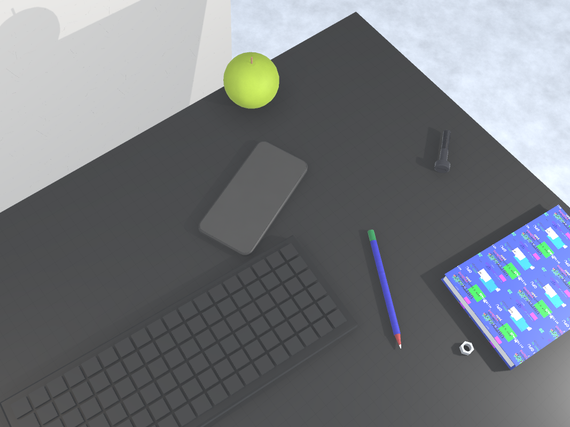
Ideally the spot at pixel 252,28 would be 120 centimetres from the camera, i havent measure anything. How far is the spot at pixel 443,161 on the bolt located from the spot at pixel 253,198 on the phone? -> around 24.6 centimetres
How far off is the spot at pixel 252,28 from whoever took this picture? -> around 172.1 centimetres
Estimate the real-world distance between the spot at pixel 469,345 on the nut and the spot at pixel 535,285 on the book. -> around 10.8 centimetres
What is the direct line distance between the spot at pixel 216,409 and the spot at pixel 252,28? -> around 128.1 centimetres
